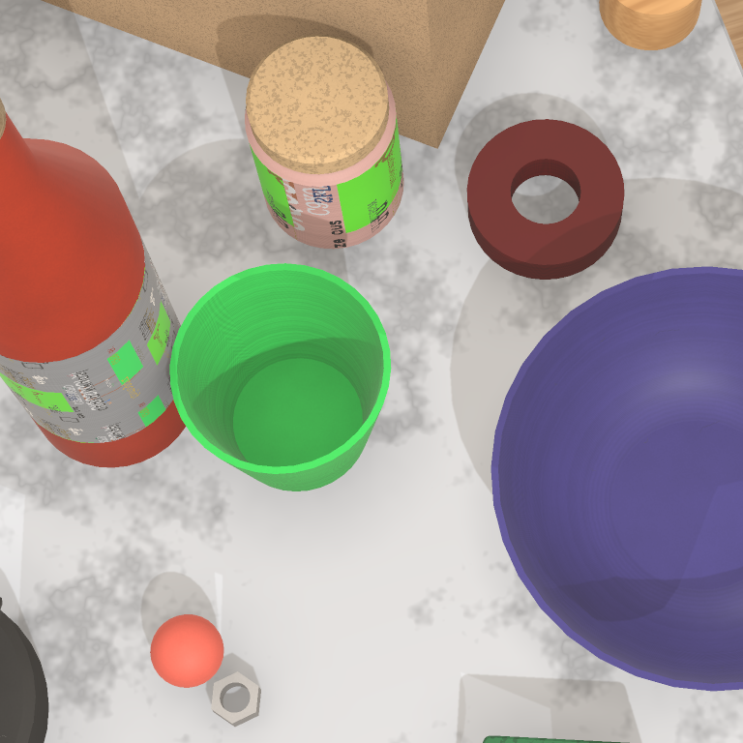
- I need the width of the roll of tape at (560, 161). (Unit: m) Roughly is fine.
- 0.07 metres
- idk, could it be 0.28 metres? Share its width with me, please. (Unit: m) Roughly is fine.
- 0.07 metres
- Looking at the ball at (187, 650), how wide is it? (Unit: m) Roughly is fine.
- 0.03 metres
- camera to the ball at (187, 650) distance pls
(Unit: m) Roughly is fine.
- 0.88 metres
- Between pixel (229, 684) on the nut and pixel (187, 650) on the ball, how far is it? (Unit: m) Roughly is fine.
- 0.03 metres
